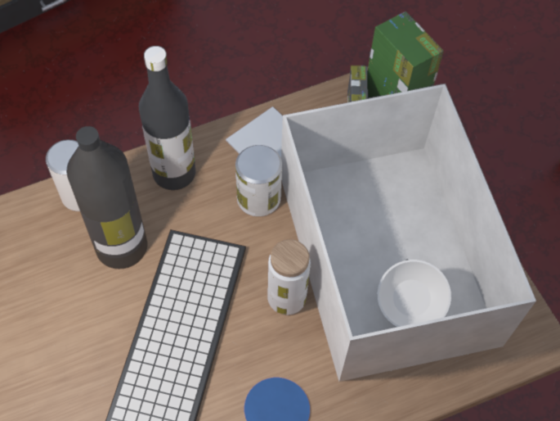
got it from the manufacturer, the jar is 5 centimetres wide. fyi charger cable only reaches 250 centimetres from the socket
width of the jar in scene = 5 centimetres
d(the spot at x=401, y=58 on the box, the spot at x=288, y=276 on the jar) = 36 centimetres
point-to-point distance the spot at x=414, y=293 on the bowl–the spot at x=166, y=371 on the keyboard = 34 centimetres
